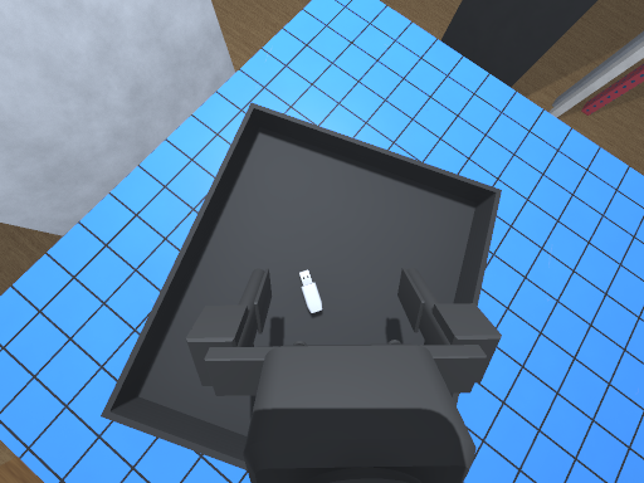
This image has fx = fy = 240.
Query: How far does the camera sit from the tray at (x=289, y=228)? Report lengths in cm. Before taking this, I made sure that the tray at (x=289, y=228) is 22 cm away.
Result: 22 cm.
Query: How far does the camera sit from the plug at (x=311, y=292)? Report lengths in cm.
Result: 19.9 cm.
